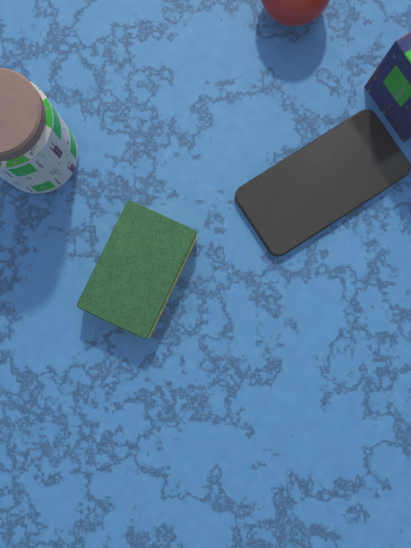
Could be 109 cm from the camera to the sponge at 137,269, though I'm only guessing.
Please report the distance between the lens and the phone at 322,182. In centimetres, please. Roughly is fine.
48
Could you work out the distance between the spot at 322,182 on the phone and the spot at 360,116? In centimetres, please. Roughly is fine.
8
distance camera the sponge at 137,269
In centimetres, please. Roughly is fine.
45
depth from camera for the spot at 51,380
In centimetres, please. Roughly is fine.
47
